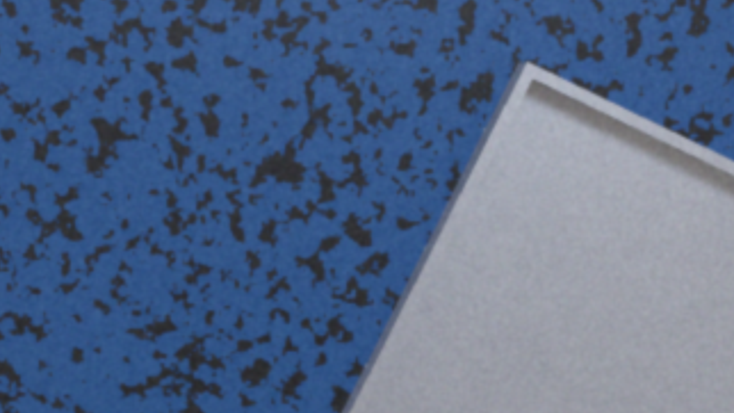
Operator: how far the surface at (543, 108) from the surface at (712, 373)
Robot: They're about 86 millimetres apart.
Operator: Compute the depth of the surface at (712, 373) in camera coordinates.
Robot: Its depth is about 302 millimetres.
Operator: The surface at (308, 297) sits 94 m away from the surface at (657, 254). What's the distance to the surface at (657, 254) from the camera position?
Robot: The depth is 297 millimetres.
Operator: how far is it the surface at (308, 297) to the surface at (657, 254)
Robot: 94 m can't be right. It looks like about 94 millimetres.
